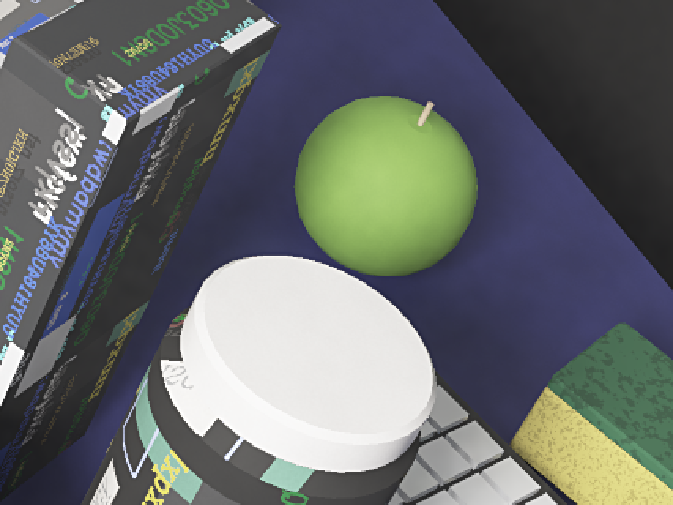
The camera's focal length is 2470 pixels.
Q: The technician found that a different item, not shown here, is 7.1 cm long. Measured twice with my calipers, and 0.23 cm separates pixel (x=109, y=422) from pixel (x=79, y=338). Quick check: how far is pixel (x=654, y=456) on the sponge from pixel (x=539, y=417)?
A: ~4.6 cm
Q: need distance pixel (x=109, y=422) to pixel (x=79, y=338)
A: Roughly 9.5 cm. The 0.23 cm figure must have the wrong number or unit.
